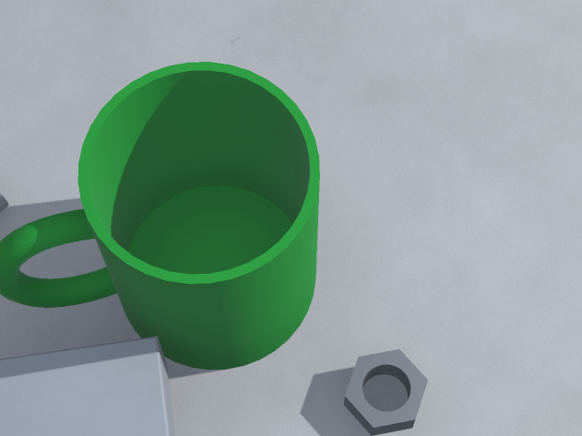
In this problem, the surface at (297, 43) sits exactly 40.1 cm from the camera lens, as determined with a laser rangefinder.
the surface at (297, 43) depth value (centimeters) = 40.1
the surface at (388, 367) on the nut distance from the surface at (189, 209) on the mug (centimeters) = 7.1
